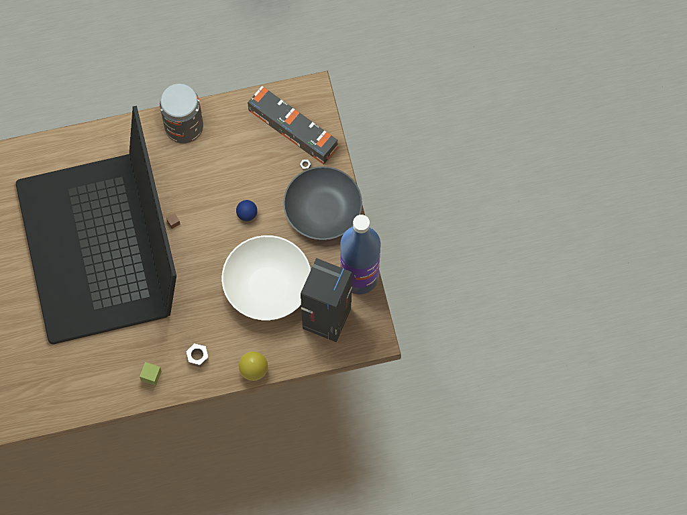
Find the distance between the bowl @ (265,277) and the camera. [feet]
approx. 11.8 ft
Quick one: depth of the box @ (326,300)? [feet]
approx. 11 ft
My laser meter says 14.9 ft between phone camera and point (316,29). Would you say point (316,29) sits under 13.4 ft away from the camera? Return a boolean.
false
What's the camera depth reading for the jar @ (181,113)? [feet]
approx. 11.8 ft
